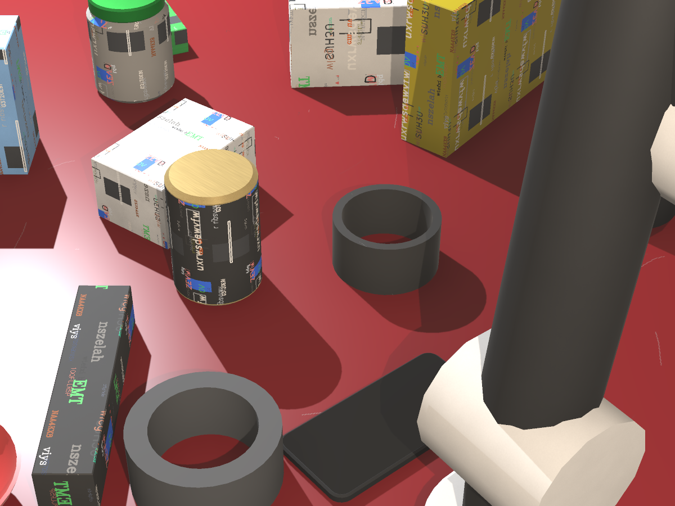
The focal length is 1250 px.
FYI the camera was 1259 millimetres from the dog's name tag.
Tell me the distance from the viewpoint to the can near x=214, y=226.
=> 970 millimetres
